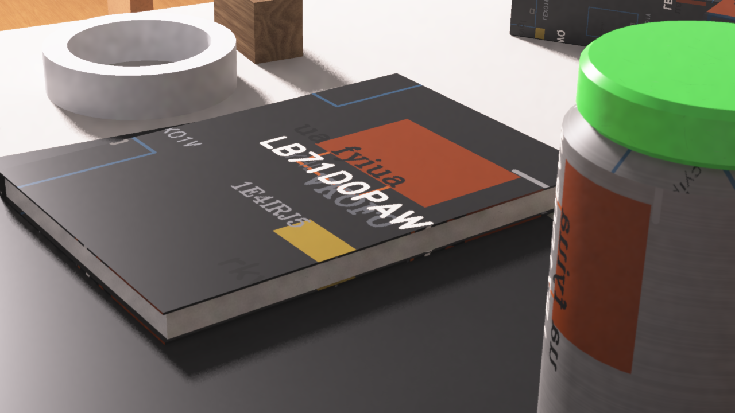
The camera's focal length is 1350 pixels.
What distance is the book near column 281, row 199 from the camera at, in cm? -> 57
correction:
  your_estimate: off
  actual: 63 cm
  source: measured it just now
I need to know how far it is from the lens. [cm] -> 63
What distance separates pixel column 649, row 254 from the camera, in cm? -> 36
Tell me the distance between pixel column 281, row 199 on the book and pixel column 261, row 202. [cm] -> 1
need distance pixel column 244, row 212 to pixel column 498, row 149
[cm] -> 14
